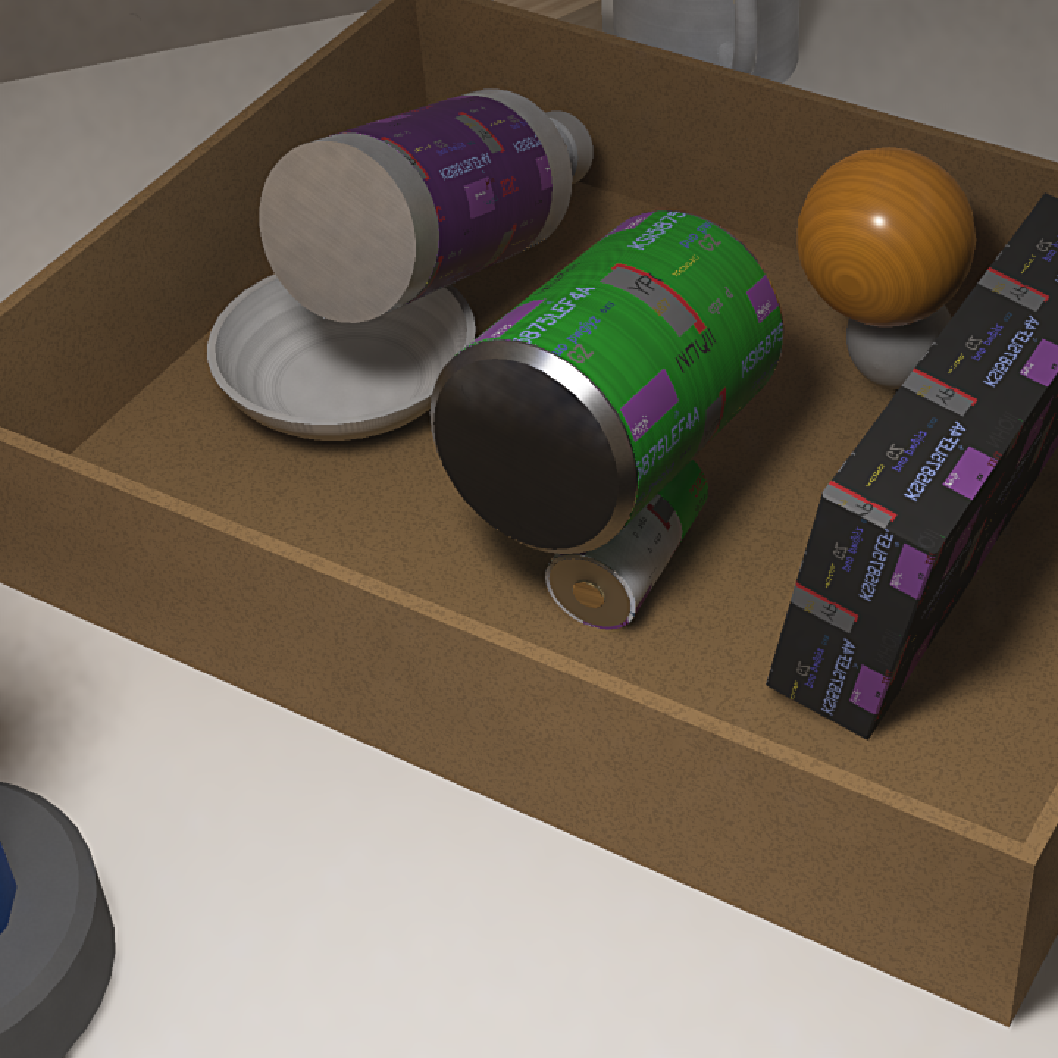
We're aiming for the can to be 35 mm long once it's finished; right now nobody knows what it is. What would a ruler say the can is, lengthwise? 125 mm
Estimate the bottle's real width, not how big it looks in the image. 60 mm
